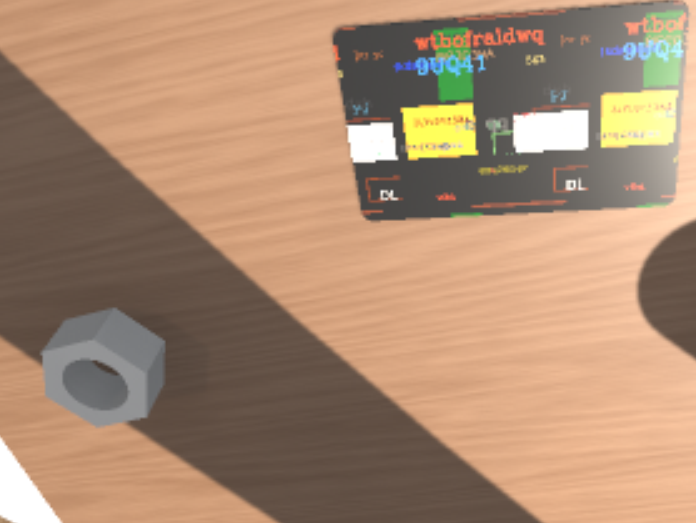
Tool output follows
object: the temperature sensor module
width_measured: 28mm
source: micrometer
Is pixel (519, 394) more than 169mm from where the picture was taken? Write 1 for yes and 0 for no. 1
